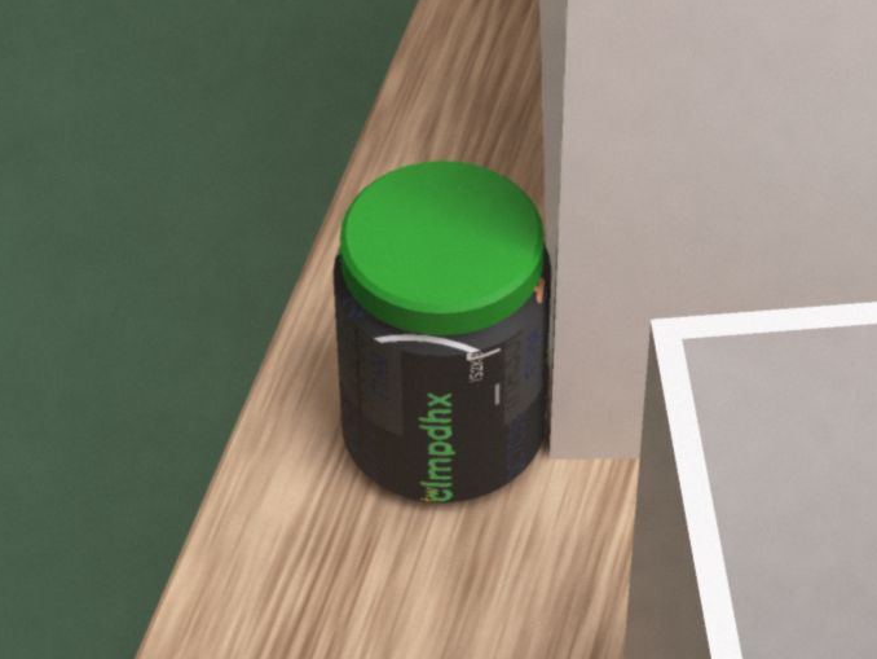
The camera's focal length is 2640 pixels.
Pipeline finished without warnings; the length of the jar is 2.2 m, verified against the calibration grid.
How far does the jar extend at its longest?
I think there's been a mix-up: it looks like 0.119 m, not 2.2 m.
